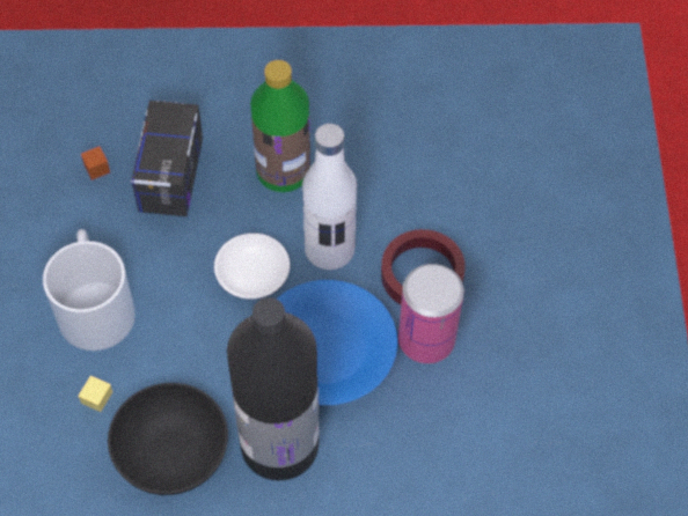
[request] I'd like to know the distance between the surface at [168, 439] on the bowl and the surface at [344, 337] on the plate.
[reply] 24 centimetres
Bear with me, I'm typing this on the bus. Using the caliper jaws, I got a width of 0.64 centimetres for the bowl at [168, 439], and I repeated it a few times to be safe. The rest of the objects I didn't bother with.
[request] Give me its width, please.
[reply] That 0.64 centimetres doesn't fit this picture. I'd estimate 13 centimetres.
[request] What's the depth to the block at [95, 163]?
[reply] 170 centimetres
